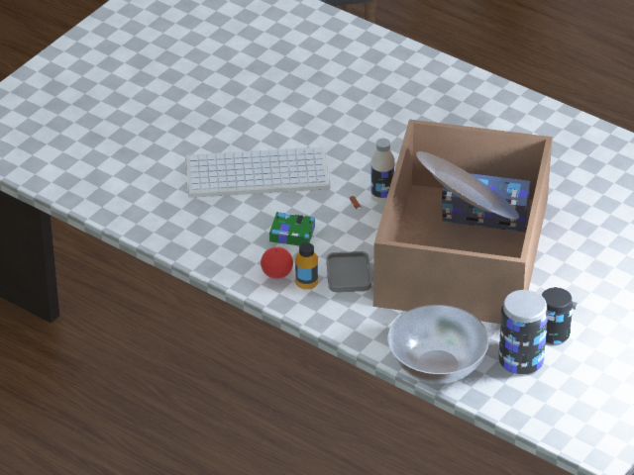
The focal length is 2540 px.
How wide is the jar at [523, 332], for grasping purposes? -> 9 cm
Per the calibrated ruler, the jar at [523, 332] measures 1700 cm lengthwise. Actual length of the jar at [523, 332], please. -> 1700 cm can't be right. It looks like about 17 cm.
